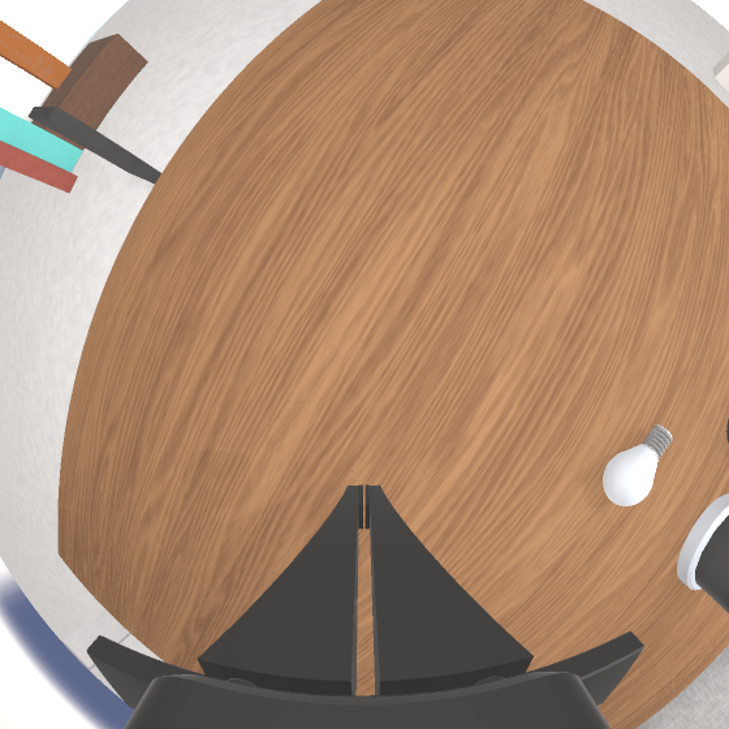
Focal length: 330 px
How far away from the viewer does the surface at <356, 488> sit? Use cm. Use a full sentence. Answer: The depth of the surface at <356, 488> is 12.7 centimeters.
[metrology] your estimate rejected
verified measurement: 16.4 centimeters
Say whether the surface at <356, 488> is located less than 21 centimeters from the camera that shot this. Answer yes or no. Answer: yes
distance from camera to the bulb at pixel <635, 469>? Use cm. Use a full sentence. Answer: The camera depth at the bulb at pixel <635, 469> is 17.2 centimeters.
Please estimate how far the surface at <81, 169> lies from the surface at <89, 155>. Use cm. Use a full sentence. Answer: Going straight from the surface at <81, 169> to the surface at <89, 155> covers 12 centimeters.
